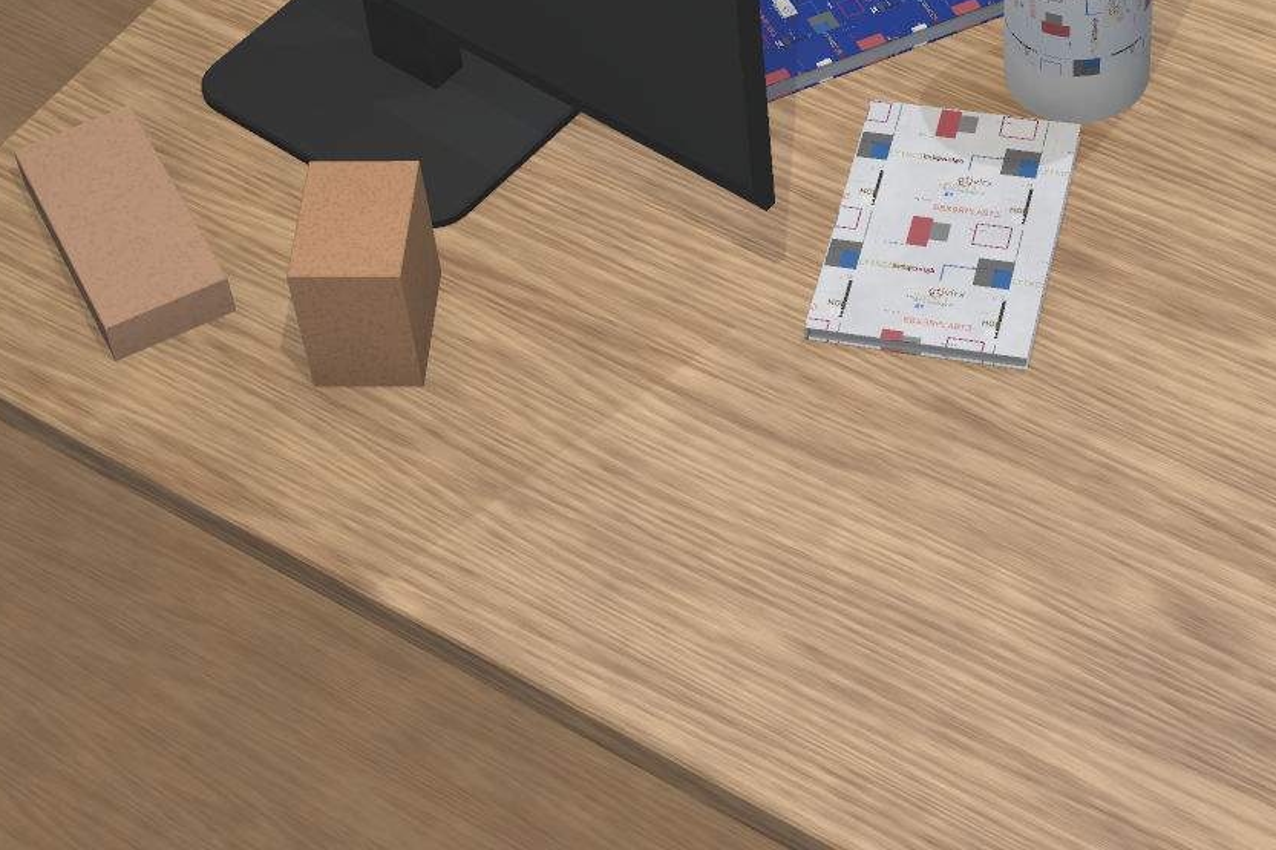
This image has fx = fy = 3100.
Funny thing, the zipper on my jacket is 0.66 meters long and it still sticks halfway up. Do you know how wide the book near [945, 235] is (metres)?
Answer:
0.13 meters
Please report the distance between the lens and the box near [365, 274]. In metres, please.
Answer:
1.73 meters
